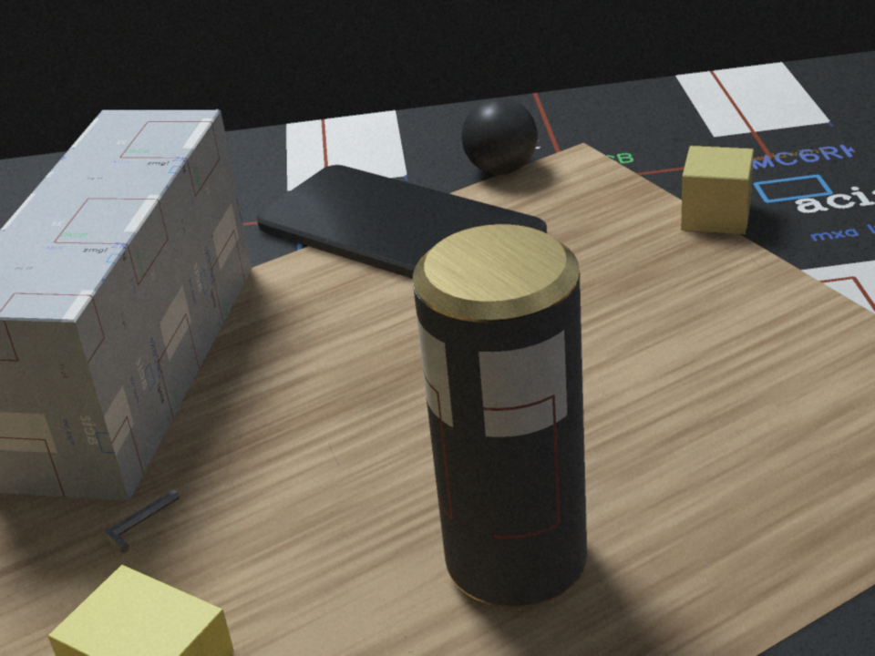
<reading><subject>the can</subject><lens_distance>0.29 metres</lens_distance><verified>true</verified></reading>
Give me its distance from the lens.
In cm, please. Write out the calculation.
Distance from the camera ≈ 29.0 cm (your figure)
No estimate is needed, so the answer is 29.0 cm.
